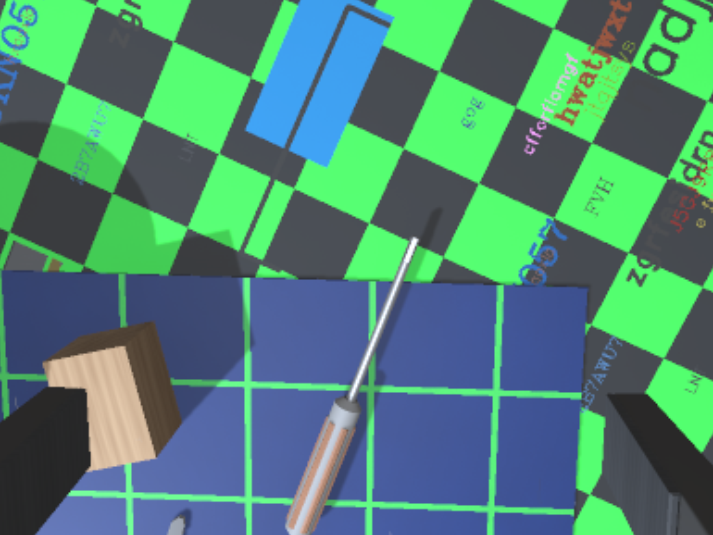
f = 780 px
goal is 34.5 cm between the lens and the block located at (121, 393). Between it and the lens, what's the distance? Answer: roughly 28.8 cm
